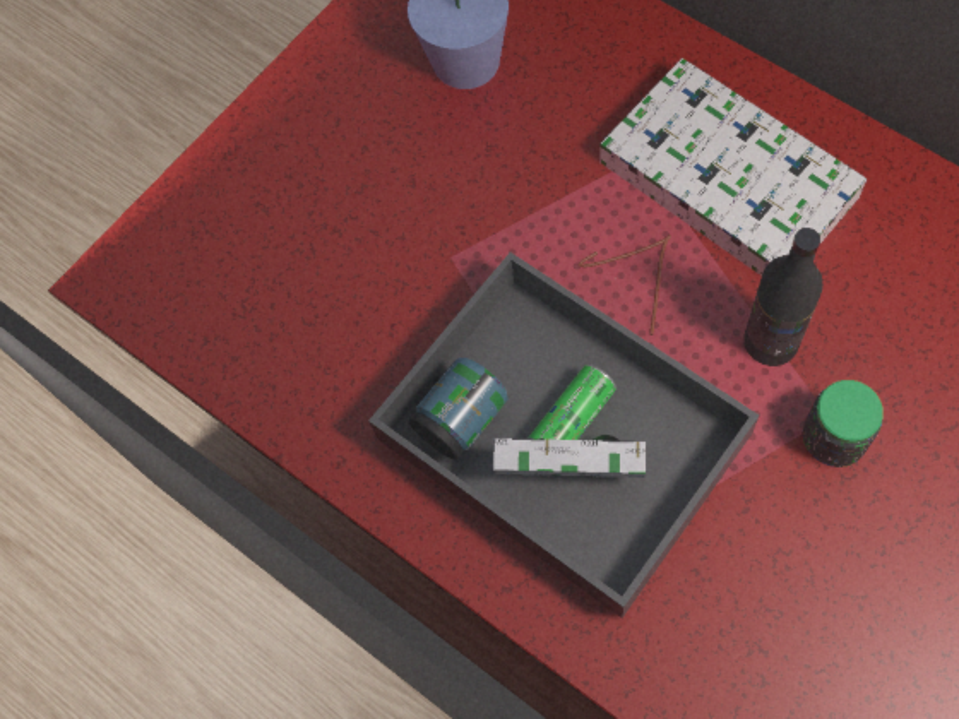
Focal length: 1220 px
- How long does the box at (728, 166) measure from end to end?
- 0.33 m
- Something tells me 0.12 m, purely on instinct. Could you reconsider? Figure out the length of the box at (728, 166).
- 0.33 m
